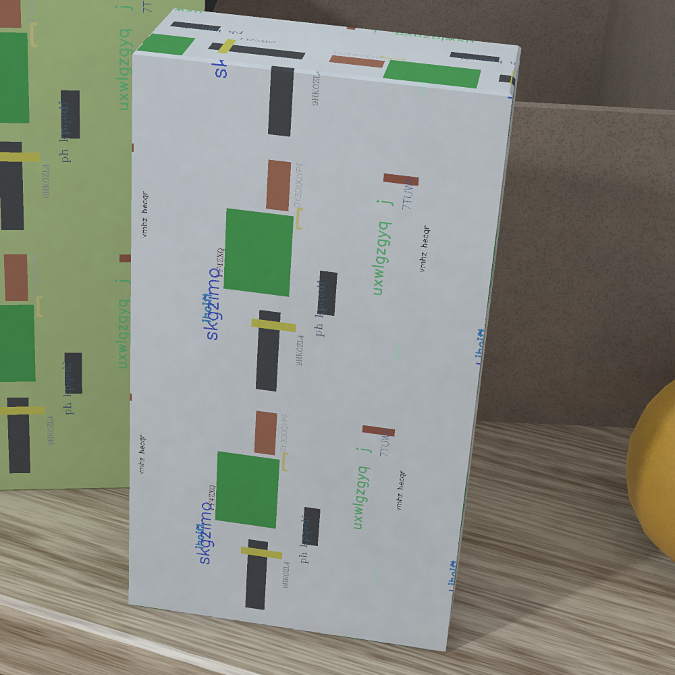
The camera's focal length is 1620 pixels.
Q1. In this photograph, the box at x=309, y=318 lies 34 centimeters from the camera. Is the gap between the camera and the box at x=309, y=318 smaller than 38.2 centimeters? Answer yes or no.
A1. Yes.

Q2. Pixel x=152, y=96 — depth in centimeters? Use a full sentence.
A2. Seen from the camera, pixel x=152, y=96 lies at a depth of 32.3 centimeters.

